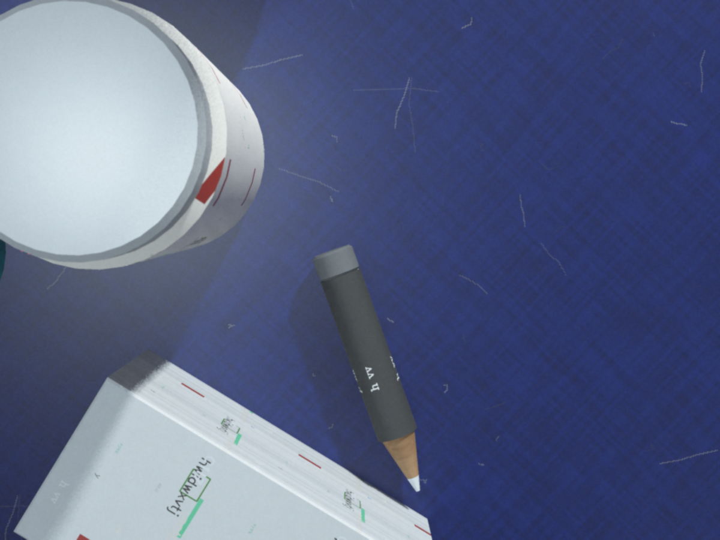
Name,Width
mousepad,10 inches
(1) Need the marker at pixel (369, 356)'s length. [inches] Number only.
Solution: 4
